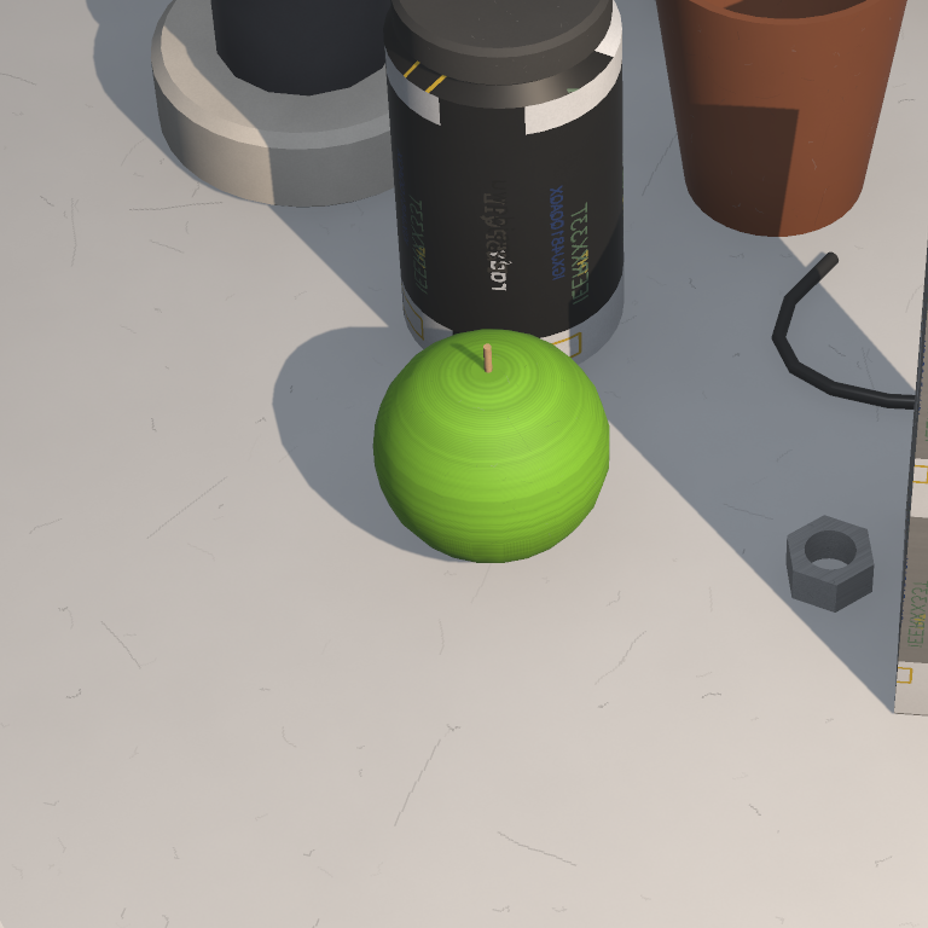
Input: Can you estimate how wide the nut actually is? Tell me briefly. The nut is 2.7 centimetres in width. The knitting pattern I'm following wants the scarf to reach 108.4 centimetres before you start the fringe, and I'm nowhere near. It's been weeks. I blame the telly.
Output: 2.7 centimetres
